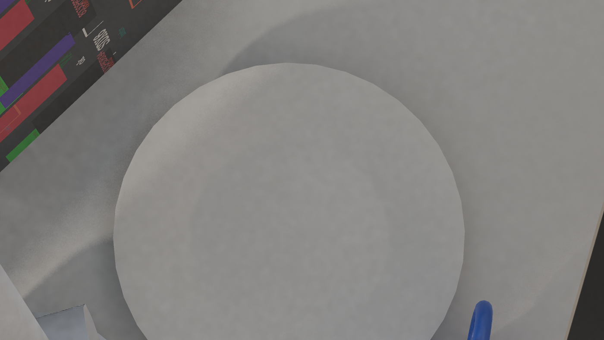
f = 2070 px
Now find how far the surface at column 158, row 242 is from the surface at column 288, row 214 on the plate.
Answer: Approximately 0.3 feet
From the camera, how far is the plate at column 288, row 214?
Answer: Approximately 4.2 feet
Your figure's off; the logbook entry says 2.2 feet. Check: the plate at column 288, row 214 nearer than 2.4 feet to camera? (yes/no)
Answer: Yes
